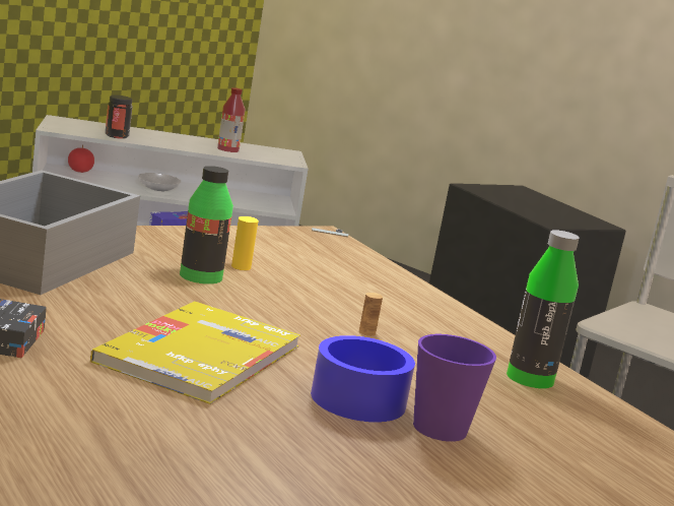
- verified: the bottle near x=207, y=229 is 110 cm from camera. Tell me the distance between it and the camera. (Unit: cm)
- 110 cm
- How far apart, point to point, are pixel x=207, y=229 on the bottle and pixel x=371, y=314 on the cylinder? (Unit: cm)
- Approximately 18.7 cm
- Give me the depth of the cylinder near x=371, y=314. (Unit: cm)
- Approximately 104.8 cm
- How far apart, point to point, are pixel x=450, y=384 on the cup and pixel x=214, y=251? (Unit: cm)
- Approximately 35.6 cm
